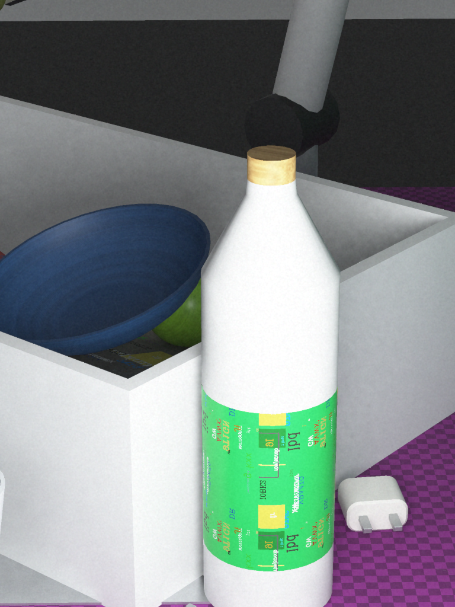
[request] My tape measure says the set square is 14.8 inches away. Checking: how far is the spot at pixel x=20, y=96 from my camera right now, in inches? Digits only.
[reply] 193.9
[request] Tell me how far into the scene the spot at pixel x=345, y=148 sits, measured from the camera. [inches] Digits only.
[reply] 176.5
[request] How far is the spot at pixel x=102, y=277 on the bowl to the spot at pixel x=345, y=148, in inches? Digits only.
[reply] 125.5
